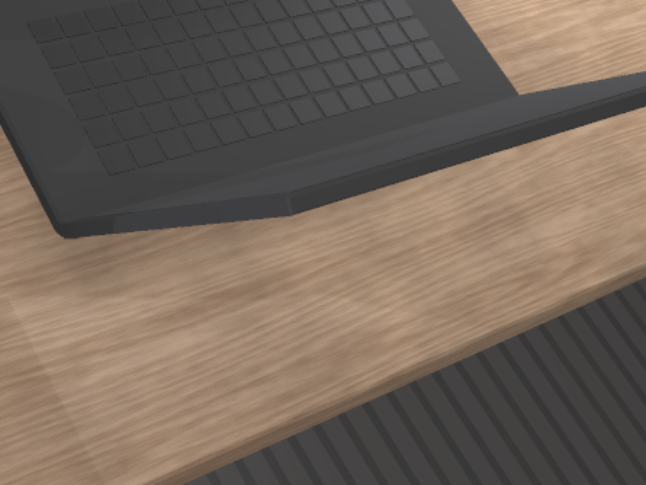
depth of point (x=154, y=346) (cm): 70.7
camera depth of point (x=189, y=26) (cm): 82
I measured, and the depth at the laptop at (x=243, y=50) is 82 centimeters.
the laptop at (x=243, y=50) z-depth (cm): 82
